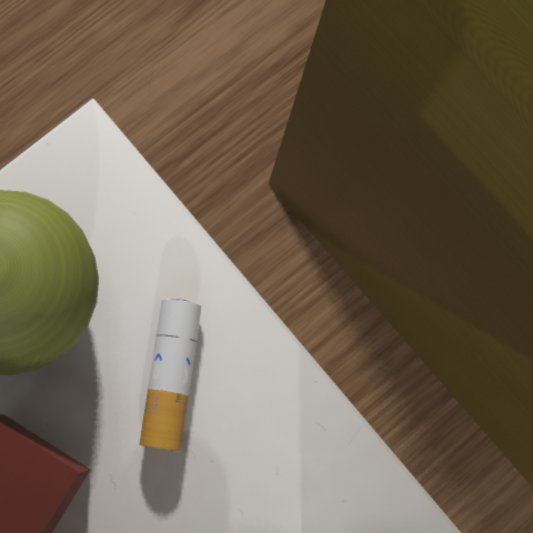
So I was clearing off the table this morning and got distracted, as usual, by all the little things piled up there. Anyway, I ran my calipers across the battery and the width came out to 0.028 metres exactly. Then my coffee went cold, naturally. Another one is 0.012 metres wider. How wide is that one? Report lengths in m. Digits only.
0.04

